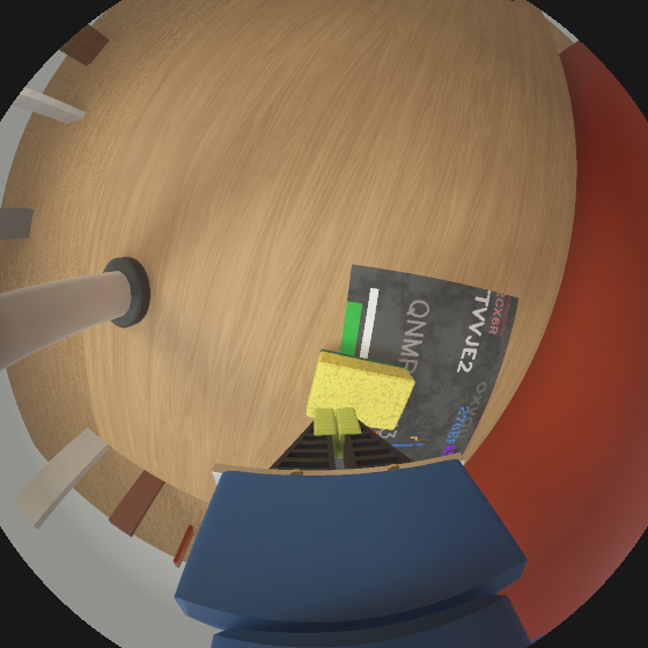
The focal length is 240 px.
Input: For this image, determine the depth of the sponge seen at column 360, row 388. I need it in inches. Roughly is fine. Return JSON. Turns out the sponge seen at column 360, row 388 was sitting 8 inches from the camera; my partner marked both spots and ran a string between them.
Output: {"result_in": 8}
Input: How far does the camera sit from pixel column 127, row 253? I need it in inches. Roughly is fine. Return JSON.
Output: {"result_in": 8}
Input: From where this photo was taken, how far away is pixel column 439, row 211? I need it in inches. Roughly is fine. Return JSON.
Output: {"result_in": 8}
